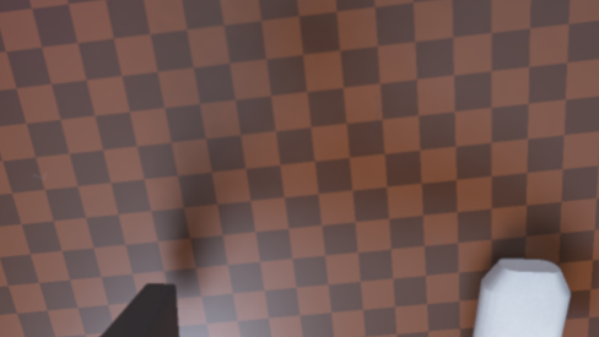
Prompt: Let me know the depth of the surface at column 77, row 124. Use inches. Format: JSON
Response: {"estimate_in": 4.2}

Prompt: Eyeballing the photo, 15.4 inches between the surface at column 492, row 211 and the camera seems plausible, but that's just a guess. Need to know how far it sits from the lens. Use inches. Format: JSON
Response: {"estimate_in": 4.4}

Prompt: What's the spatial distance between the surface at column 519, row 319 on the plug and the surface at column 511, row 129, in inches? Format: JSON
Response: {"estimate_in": 1.9}

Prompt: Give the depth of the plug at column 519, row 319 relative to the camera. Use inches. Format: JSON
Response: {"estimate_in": 4.3}

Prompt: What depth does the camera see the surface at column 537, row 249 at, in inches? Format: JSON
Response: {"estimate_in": 4.5}

